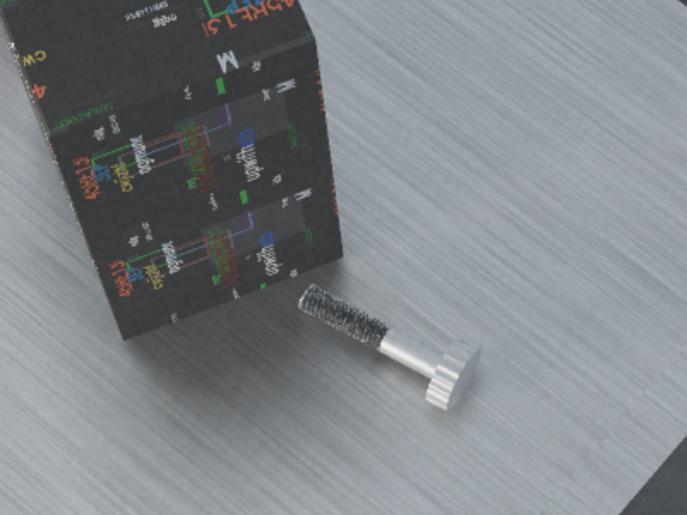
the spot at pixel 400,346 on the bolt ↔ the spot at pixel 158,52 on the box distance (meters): 0.129
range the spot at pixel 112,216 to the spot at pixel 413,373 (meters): 0.106
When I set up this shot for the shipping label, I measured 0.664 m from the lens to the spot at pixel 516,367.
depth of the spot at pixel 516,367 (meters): 0.664
